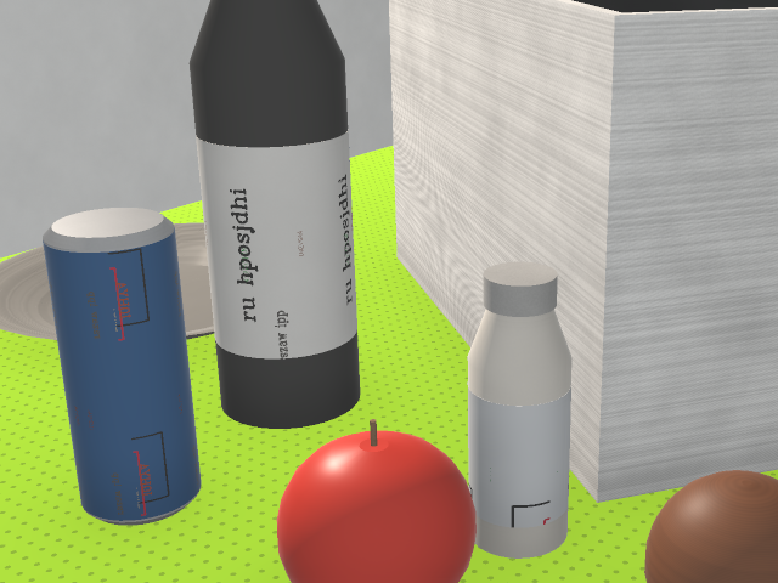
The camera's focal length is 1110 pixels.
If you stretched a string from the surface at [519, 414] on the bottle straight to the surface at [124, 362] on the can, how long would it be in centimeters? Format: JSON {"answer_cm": 17}
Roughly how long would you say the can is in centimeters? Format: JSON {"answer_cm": 14}
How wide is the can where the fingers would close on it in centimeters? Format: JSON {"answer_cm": 5}
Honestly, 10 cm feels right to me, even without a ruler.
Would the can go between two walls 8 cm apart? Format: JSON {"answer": true}
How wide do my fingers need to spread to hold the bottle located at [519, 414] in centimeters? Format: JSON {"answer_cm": 4}
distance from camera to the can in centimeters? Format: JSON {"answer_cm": 46}
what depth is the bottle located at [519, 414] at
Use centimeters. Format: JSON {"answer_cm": 45}
